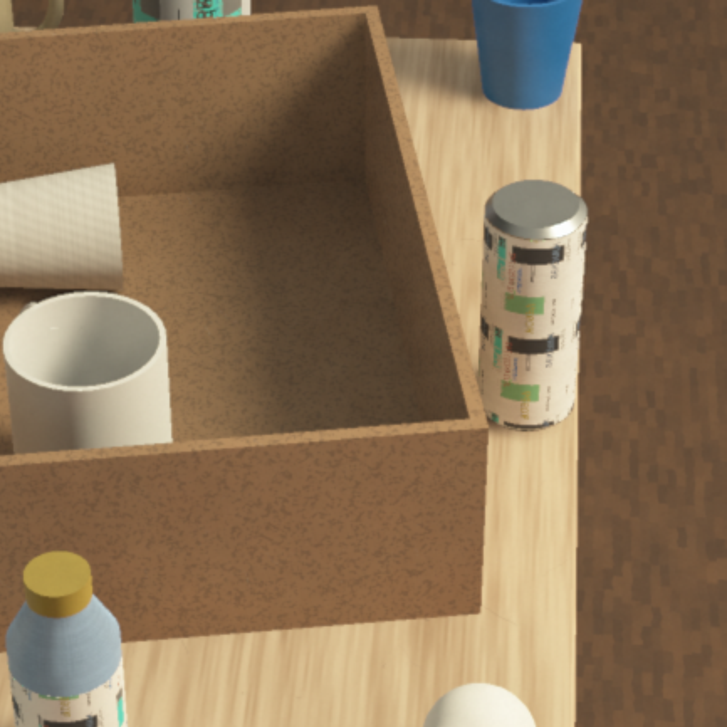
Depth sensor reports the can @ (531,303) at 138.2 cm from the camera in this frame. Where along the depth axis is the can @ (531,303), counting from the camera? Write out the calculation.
Distance from the camera = 138.2 cm (as stated)
No estimate is needed, so the answer is 138.2 cm.
